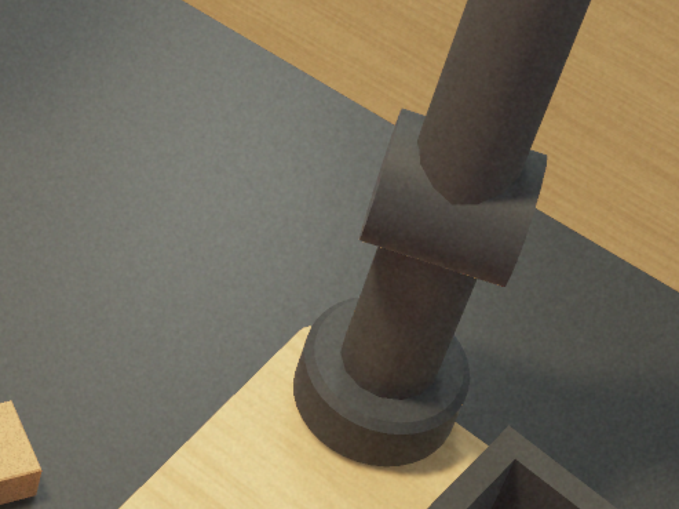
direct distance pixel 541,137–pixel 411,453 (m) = 1.437
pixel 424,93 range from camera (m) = 2.613
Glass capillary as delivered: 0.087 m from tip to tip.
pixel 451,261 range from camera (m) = 1.099
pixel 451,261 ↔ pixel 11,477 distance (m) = 0.22
